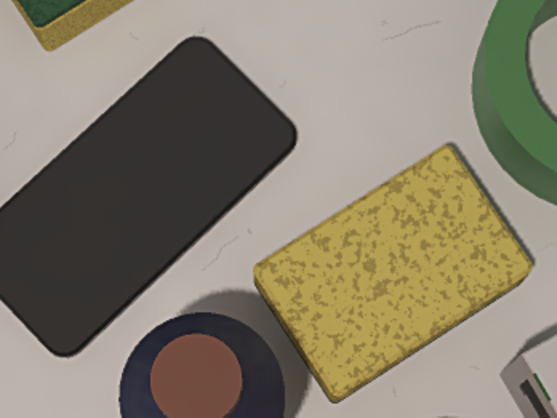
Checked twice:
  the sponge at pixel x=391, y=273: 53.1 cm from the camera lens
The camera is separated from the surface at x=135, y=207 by 55.4 cm.
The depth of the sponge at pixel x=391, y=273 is 53.1 cm.
